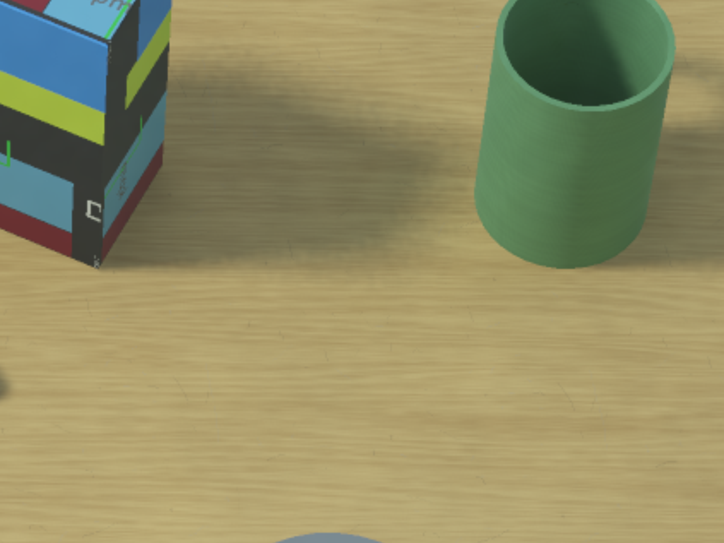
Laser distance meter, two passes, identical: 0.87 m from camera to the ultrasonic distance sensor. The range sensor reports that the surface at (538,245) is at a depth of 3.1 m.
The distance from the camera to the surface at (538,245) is 3.1 m.
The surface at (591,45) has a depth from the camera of 3.1 m.
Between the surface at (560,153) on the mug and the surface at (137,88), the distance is 0.24 m.
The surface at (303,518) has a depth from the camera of 3 m.
